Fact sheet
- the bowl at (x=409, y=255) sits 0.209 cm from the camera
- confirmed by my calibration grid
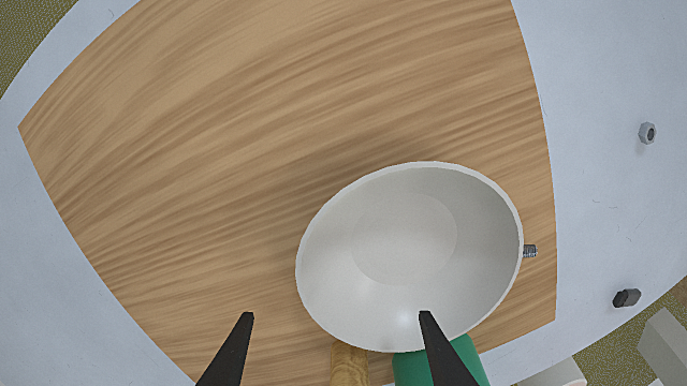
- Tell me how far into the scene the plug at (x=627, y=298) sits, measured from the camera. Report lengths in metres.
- Approximately 0.232 metres.
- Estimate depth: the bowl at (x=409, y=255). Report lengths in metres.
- Roughly 0.209 metres. The 0.209 cm figure must have the wrong number or unit.
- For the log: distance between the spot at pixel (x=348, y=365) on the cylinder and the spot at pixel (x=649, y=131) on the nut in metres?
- The distance is about 0.312 metres.
